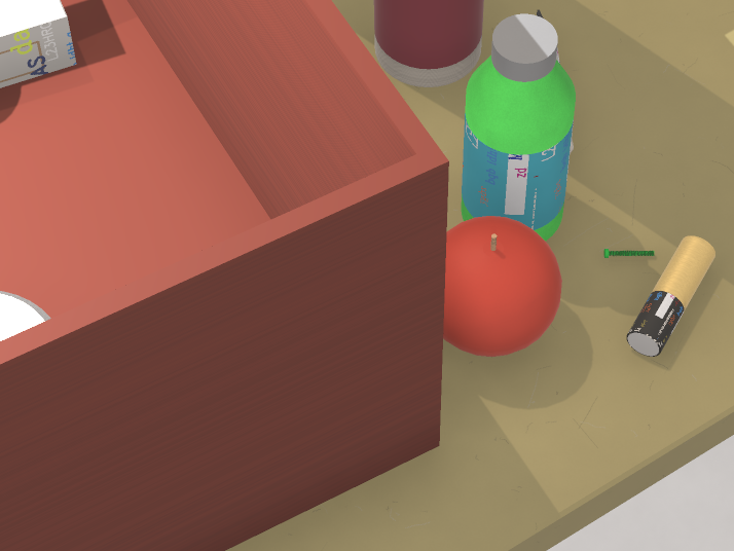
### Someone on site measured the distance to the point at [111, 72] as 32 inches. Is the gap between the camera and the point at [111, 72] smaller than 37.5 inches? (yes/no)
yes

